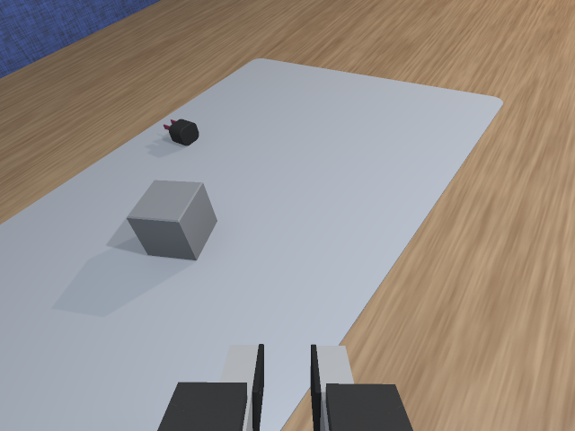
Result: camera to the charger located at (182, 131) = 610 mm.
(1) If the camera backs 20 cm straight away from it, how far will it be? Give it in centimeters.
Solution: 81
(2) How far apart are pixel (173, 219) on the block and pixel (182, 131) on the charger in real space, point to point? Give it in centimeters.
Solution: 24
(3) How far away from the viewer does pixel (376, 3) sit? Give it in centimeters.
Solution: 97
